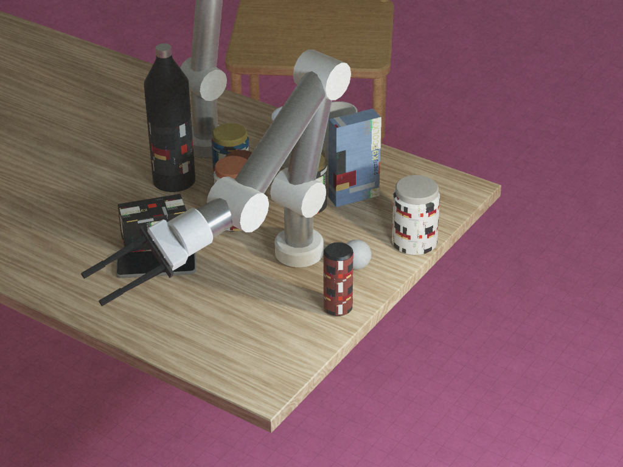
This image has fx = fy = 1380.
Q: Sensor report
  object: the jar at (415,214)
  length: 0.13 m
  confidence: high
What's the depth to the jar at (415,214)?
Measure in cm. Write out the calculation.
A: Actual size = 13.0 cm (your figure)
Edge pixels: (414, 255), (417, 175)
Apparent size = √((417 - 414)² + (255 - 175)²) = 80 px
Distance = focal length × actual size / apparent size = 1380 × 13.0 / 80 = 224.2 cm
